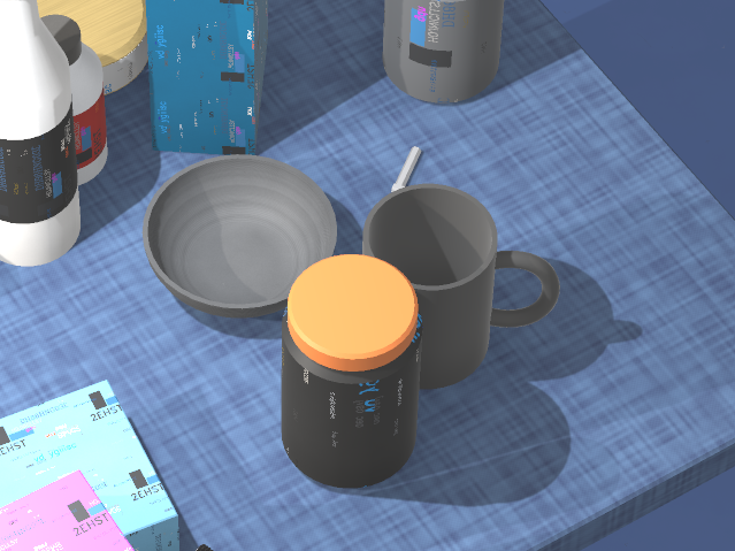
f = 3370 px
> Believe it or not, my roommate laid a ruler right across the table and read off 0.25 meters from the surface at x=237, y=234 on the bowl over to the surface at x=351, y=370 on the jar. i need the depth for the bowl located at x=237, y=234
Around 2.28 meters.
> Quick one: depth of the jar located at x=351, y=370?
Around 2.05 meters.
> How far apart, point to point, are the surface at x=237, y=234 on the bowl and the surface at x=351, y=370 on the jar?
0.25 meters.
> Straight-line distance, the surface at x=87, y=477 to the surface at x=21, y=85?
Around 0.25 meters.
